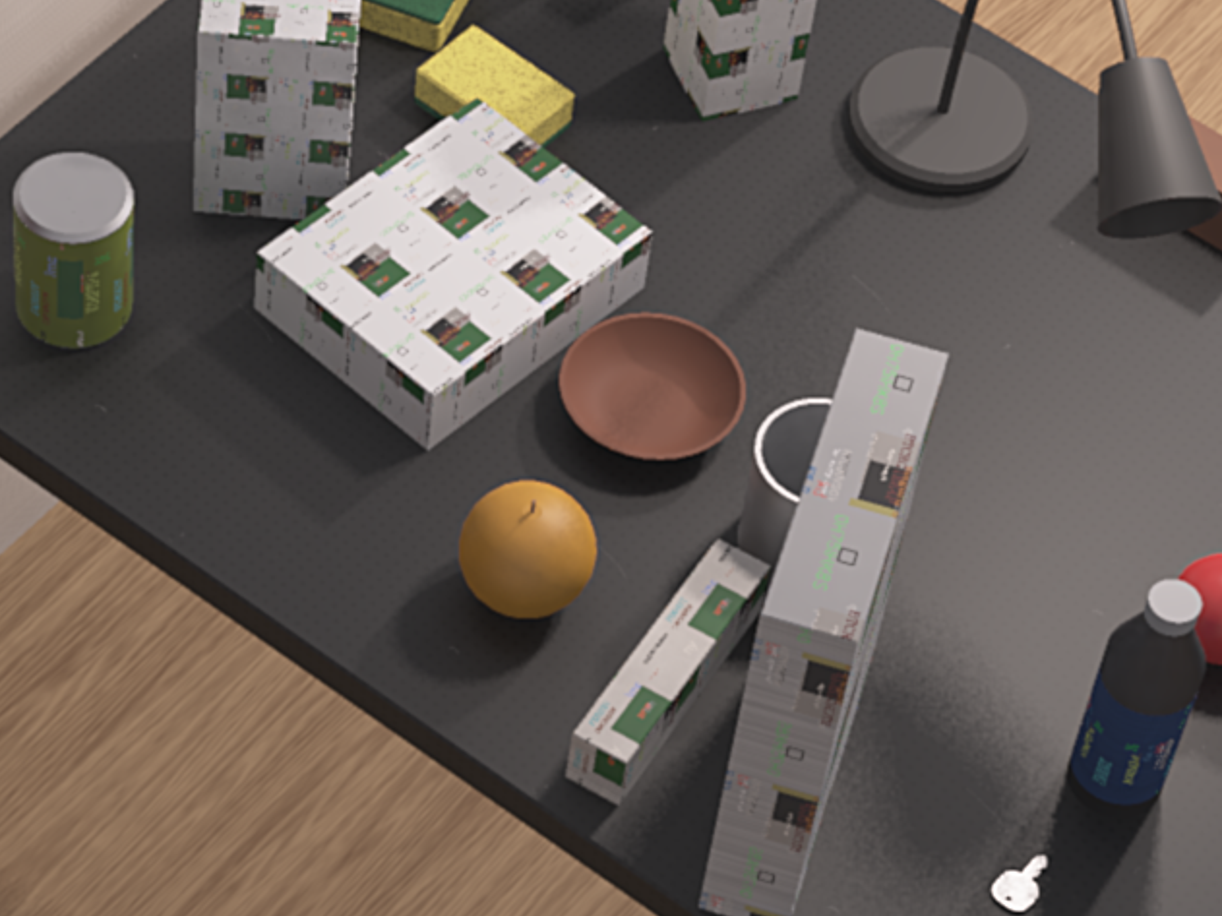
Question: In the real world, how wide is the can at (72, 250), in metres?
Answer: about 0.07 metres

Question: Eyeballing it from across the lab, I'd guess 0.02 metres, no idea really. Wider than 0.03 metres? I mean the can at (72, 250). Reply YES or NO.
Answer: YES

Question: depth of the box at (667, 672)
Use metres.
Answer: about 2.56 metres

